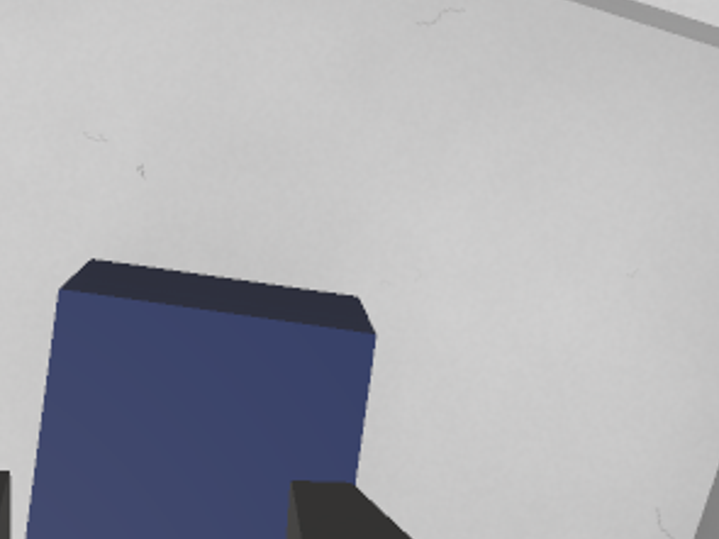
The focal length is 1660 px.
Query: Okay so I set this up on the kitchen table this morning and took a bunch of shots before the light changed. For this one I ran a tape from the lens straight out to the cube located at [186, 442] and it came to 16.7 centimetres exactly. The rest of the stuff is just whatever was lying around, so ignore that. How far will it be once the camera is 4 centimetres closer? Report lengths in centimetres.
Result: 12.7
